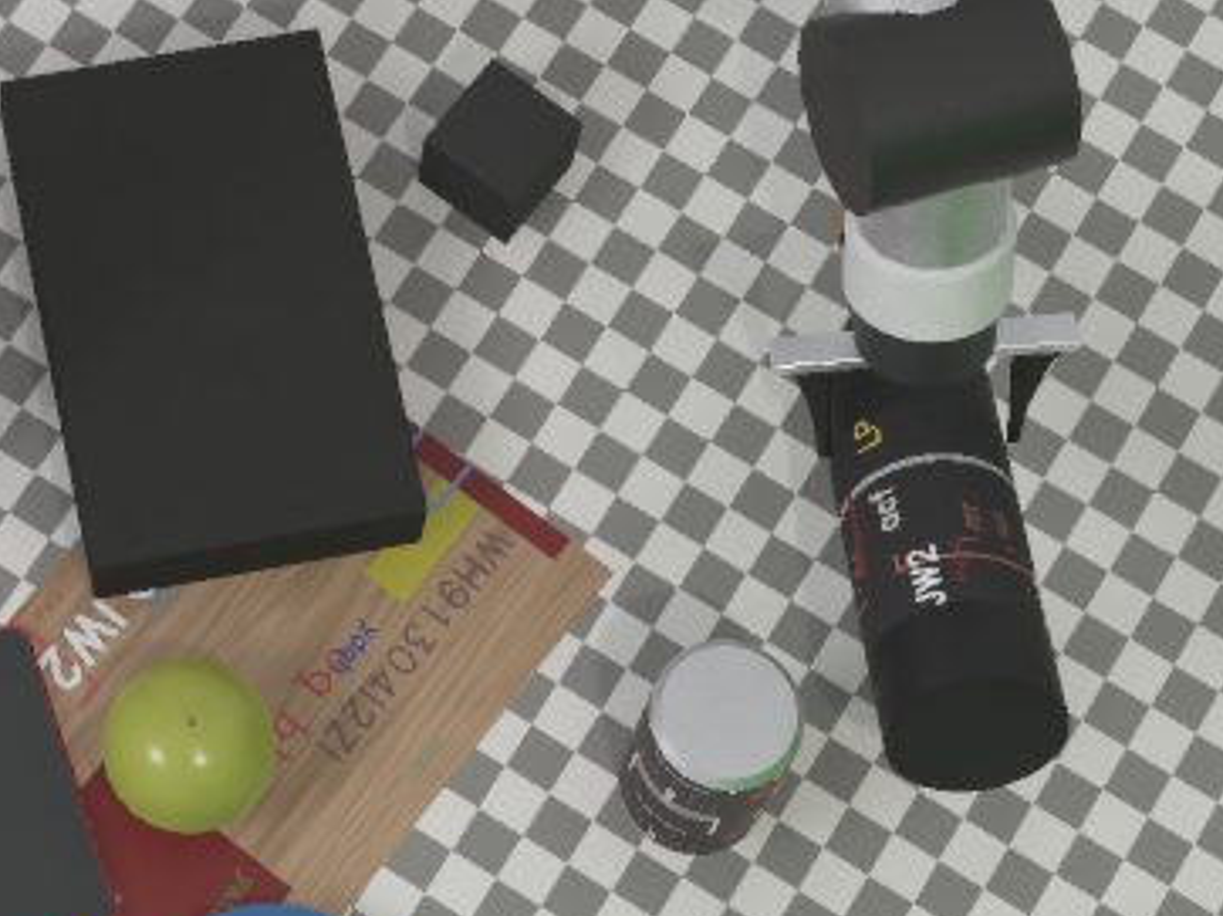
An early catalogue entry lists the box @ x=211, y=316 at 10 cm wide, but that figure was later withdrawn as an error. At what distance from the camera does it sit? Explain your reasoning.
Physical span ≈ 15.3 cm
Opposite edges: (44, 343), (372, 280)
Span in pixels = √((372 - 44)² + (343 - 280)²) = 334 px
Focal length ≈ 4370 px
Depth = focal length × physical span / span in pixels = 4370 × 15.3 / 334 = 200.2 cm
